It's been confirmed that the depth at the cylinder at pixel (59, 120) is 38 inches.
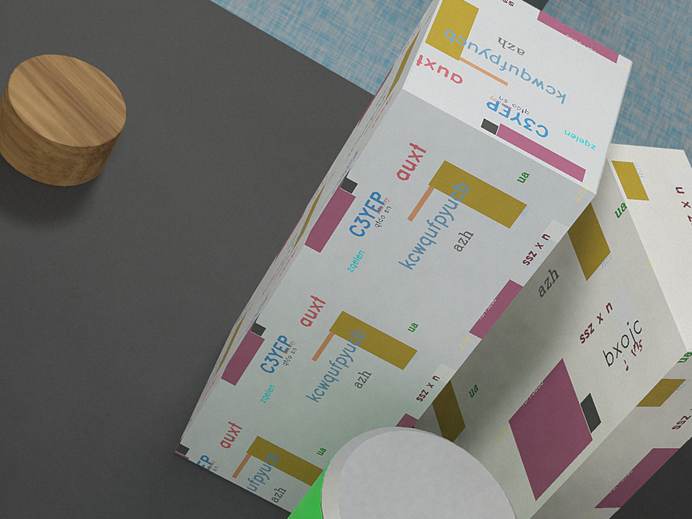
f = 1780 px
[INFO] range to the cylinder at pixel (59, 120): 38 inches
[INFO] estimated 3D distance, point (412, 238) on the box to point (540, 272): 5.2 inches
